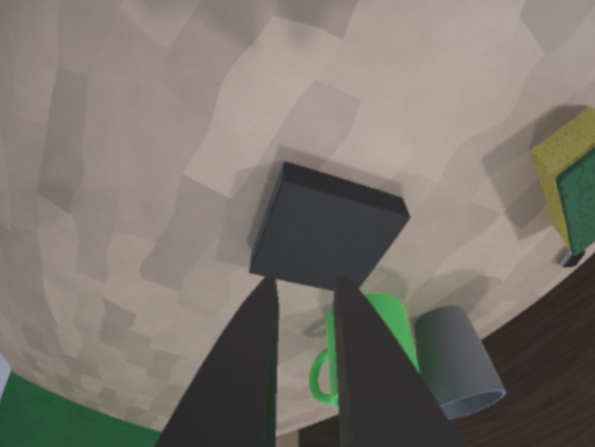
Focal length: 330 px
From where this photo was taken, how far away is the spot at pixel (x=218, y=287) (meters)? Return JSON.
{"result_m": 0.269}
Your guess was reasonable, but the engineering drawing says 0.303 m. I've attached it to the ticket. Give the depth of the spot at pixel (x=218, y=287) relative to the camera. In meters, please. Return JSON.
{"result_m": 0.303}
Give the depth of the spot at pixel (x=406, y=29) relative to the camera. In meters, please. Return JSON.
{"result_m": 0.153}
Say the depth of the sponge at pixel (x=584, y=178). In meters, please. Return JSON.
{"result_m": 0.163}
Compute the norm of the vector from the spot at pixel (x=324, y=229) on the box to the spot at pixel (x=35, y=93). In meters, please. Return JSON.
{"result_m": 0.236}
